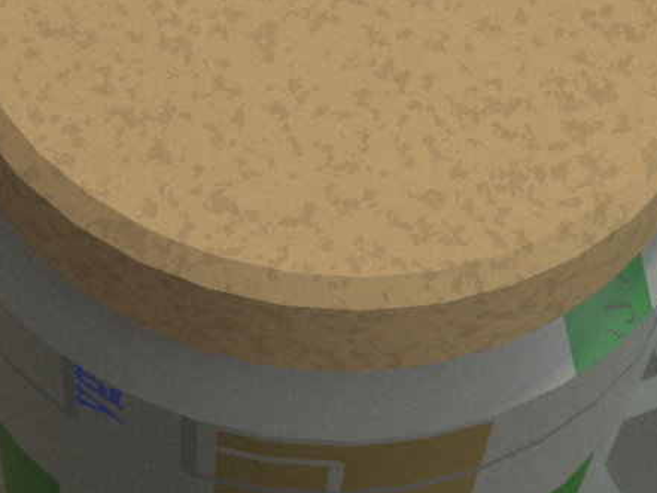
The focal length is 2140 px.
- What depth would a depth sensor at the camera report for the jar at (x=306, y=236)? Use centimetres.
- 17.6 cm, roughly.
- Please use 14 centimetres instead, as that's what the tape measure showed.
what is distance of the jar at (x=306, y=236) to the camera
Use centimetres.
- 14 cm.
